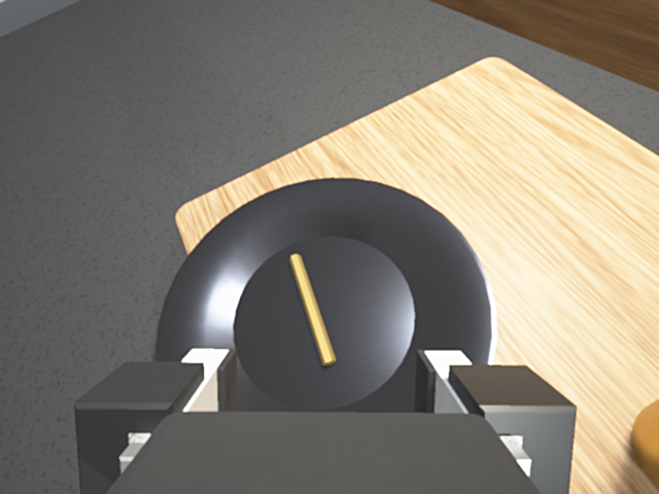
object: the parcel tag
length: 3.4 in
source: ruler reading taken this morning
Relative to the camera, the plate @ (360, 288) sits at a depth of 10.1 in.
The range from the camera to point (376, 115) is 14 in.
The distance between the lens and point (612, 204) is 10.5 in.
